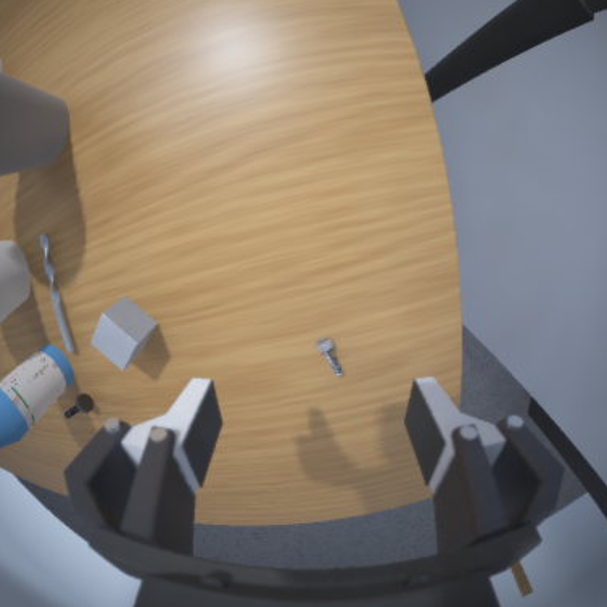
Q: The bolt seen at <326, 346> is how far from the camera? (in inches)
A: About 7.5 in from the camera.
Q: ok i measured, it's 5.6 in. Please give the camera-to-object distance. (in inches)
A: That's 5.6 in.
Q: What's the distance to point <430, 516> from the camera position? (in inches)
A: It's 52 in away.
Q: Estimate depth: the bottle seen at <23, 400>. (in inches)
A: The depth is 4.6 in.
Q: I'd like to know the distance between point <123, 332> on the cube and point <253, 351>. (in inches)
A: 2.7 in
